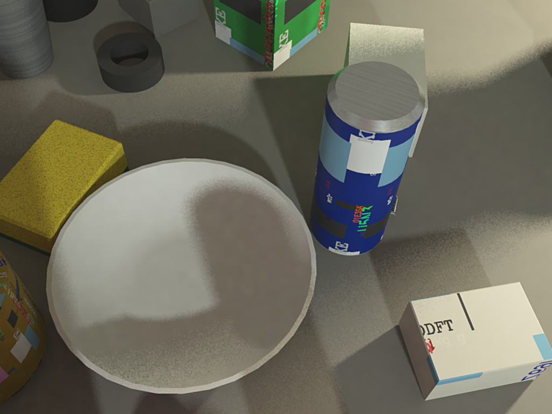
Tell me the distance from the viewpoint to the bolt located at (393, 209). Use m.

Around 0.438 m

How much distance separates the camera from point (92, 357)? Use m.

Around 0.34 m

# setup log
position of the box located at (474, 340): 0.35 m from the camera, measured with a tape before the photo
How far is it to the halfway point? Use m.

0.175 m

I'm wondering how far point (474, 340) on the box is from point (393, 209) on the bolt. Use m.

Around 0.121 m

